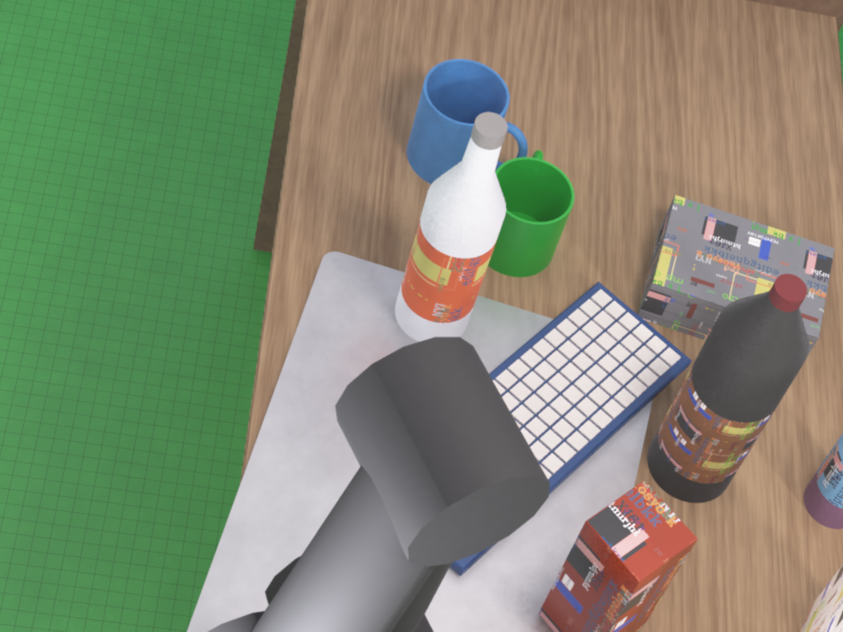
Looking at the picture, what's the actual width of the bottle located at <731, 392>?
0.09 m
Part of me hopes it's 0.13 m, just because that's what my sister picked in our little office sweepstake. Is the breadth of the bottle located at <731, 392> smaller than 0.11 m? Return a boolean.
true
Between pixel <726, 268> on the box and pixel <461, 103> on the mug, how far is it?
0.34 m
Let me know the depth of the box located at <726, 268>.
1.97 m
